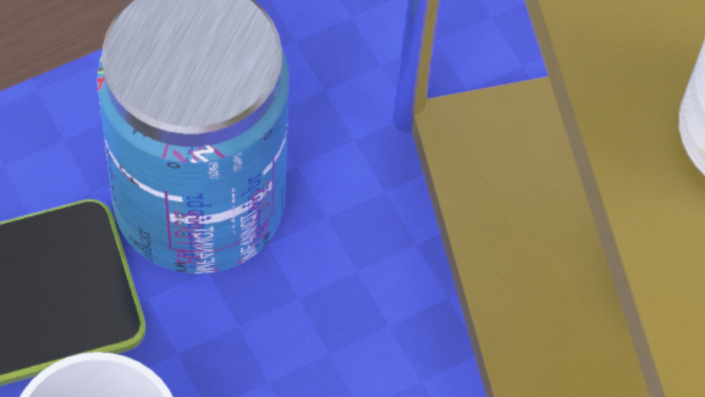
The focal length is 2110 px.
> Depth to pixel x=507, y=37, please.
Roughly 99.7 centimetres from the viewpoint.
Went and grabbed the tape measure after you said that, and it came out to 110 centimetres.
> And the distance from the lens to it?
Based on your figure, 110 centimetres.
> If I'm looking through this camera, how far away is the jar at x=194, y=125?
90.5 centimetres.
